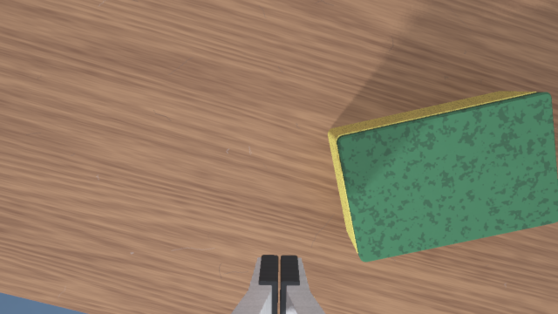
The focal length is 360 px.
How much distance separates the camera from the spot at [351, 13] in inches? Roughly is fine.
8
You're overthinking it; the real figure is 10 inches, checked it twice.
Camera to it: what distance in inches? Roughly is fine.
10
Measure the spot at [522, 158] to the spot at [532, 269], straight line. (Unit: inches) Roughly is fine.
5
